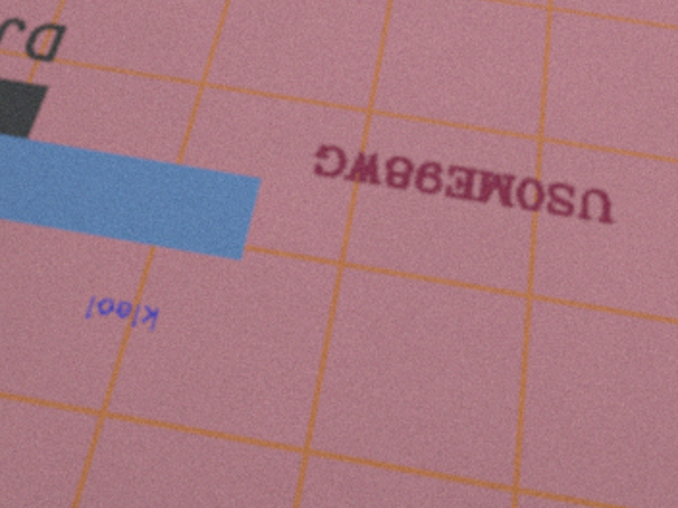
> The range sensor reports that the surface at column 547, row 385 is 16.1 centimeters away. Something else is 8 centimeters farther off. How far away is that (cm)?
24.1 centimeters.
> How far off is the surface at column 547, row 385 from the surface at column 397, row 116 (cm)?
Roughly 7.3 centimeters.
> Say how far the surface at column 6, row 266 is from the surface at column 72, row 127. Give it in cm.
Roughly 3.7 centimeters.
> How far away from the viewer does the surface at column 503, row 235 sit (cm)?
Roughly 17.6 centimeters.
